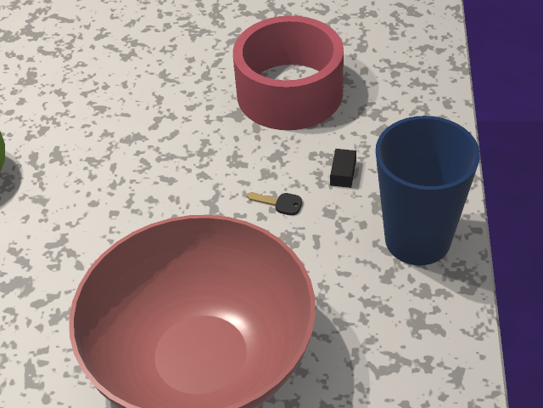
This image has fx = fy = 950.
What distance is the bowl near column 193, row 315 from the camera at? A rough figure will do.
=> approximately 67 cm
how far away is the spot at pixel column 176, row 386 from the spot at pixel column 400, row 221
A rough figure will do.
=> approximately 19 cm
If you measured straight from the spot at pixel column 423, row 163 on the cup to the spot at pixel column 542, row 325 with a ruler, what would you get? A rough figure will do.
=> approximately 105 cm
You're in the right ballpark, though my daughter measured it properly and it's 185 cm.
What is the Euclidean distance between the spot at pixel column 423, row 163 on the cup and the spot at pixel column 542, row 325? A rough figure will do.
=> 185 cm
